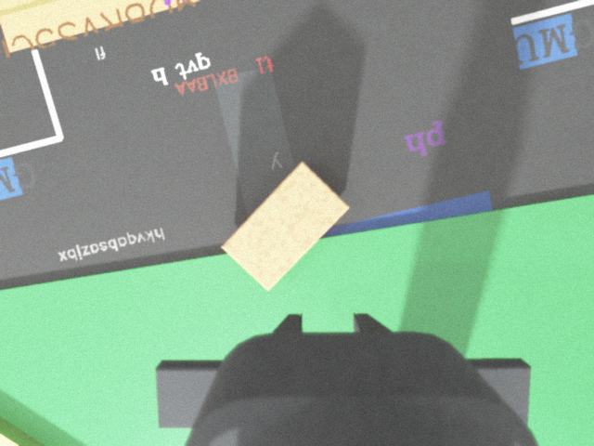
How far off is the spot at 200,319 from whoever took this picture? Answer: 248 mm
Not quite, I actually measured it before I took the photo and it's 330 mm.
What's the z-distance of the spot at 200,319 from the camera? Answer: 330 mm
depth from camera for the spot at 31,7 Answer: 310 mm
